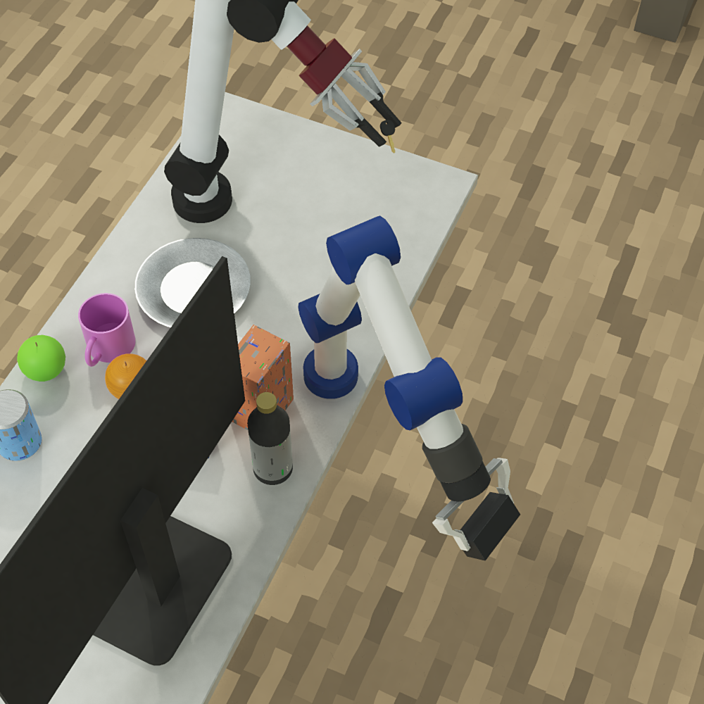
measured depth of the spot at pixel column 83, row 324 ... 2.09m
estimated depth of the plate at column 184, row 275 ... 2.22m
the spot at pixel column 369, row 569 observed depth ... 2.84m
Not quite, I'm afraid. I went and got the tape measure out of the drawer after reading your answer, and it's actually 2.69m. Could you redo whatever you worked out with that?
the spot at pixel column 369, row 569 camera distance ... 2.69m
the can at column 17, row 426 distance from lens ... 1.82m
